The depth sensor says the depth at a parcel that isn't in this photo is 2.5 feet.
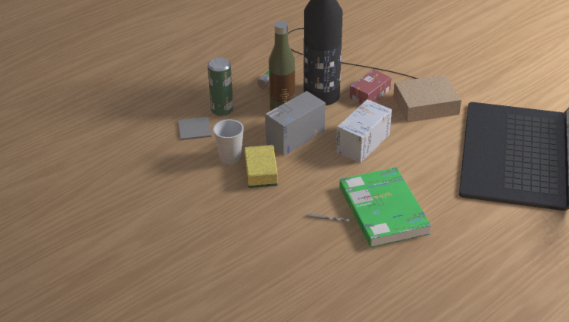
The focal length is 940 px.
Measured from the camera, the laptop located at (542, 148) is 6.8 feet away.
